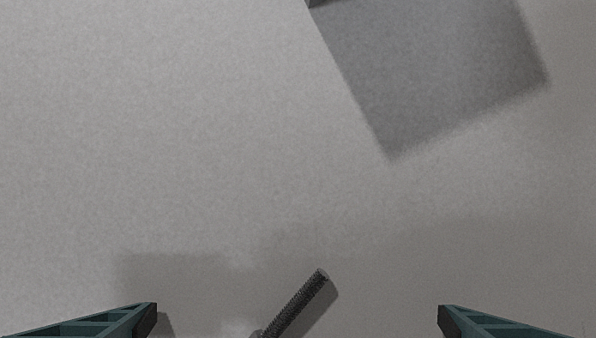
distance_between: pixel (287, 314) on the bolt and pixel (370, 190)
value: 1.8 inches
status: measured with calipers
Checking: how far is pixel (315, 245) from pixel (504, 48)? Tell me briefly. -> It comes to 3.3 inches.
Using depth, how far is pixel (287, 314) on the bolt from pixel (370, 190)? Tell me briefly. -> 1.8 inches
